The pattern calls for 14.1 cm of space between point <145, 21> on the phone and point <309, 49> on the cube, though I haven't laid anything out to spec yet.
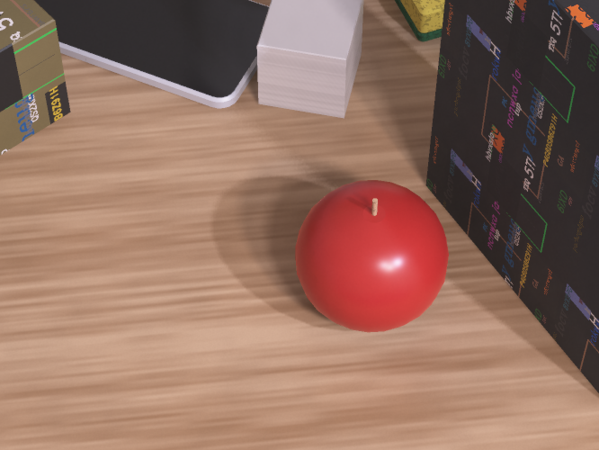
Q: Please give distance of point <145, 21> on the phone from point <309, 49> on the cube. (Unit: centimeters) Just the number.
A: 11.5
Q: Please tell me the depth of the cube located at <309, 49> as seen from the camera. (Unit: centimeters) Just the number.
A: 86.6
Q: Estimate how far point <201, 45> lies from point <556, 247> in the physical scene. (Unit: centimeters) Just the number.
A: 25.4
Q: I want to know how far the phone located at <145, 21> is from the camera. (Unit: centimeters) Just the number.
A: 93.2
